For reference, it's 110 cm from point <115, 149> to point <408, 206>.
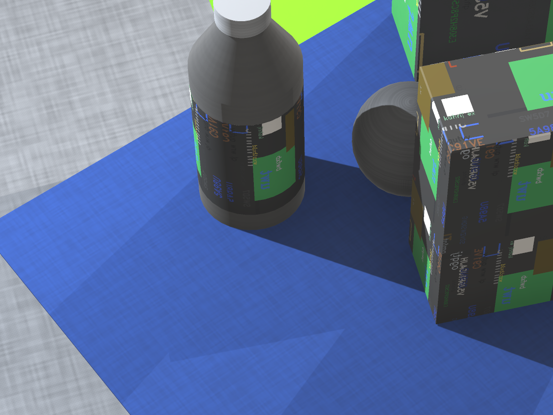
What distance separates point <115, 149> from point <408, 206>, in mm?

1100

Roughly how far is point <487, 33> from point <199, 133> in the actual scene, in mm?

243

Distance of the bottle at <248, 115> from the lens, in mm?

1193

